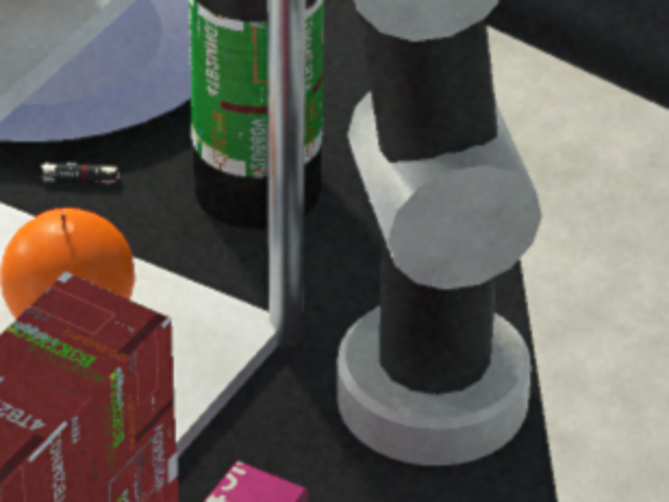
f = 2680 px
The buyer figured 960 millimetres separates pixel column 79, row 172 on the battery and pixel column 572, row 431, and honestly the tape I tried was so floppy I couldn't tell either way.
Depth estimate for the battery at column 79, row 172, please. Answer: ~1599 millimetres
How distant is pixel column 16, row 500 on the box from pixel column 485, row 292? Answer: ~348 millimetres
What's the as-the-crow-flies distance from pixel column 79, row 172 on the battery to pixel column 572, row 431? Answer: ~838 millimetres
